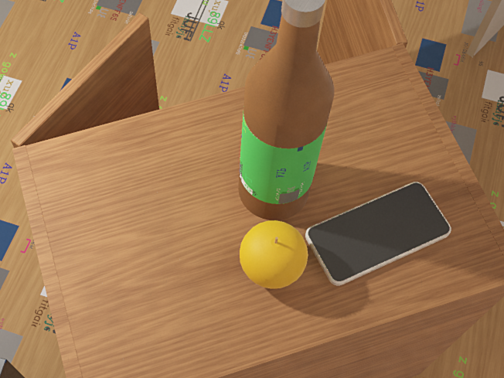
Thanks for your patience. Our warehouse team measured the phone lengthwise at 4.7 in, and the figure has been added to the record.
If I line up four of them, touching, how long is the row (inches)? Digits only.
18.8
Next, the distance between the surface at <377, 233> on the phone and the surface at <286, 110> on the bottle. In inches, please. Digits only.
7.4
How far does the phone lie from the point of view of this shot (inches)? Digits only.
25.6
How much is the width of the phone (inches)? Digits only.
2.3
